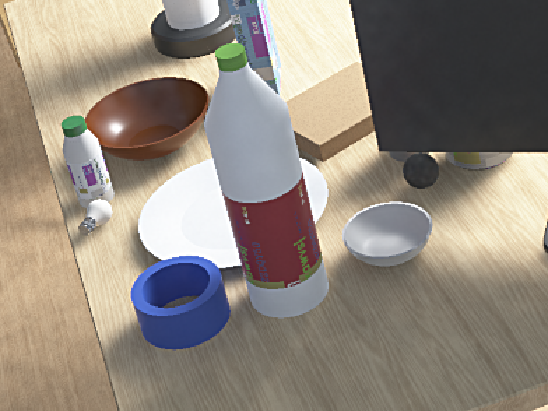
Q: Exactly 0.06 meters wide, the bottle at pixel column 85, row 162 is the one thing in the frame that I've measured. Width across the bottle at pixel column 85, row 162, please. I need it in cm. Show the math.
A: Real span ≈ 6.0 cm (as stated)
No estimate is needed, so the answer is 6.0 cm.
